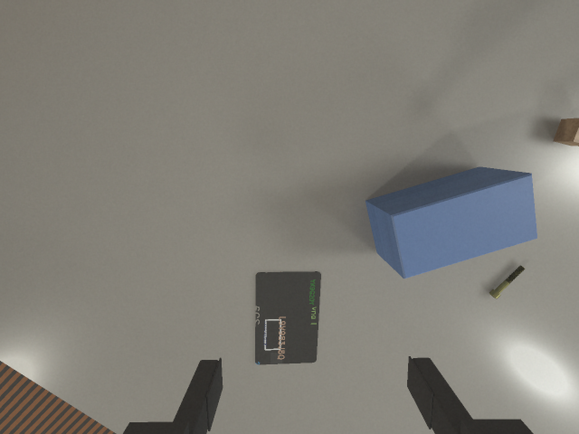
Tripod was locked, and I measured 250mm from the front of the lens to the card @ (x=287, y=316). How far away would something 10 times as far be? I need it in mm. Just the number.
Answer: 2500
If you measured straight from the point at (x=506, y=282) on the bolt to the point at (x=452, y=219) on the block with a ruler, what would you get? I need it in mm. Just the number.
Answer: 109
